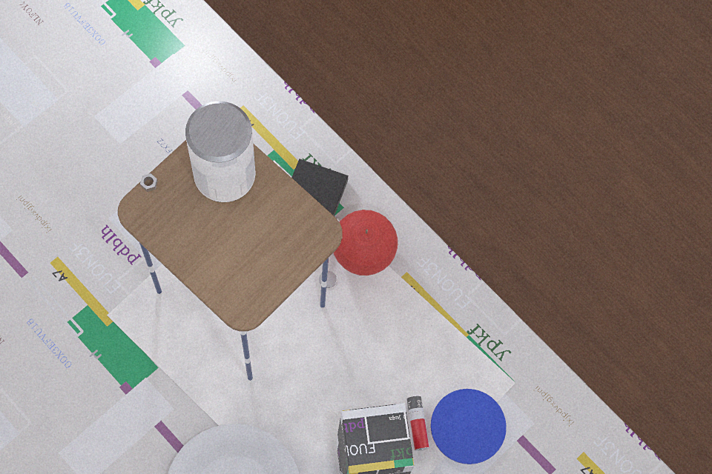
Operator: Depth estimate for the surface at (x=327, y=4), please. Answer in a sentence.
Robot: Its depth is about 2.67 m.
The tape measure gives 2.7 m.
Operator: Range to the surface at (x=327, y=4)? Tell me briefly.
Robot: Using the given value, 2.7 m.
